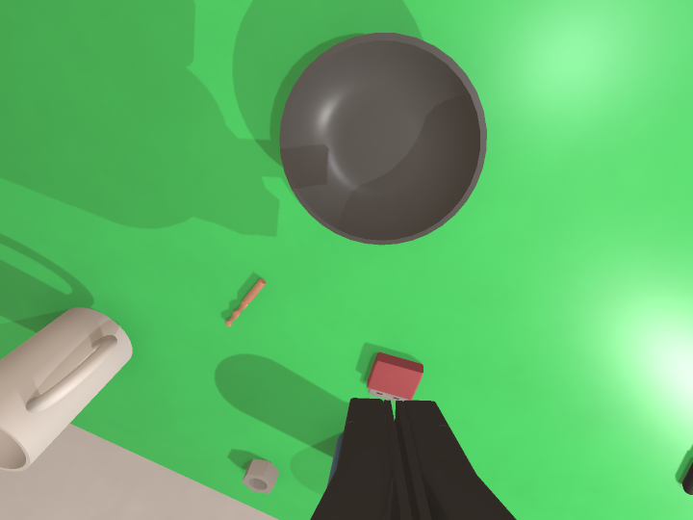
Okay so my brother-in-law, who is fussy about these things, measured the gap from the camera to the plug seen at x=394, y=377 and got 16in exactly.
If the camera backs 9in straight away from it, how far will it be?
25in
